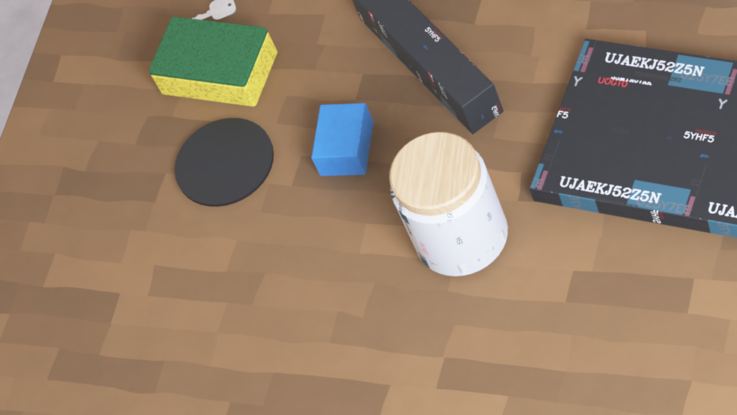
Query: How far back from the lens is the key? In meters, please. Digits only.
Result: 2.19
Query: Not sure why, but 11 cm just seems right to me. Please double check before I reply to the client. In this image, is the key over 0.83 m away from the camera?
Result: yep
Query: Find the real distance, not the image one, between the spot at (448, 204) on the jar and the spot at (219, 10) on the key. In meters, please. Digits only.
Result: 0.44
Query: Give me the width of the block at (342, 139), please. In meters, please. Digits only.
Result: 0.05
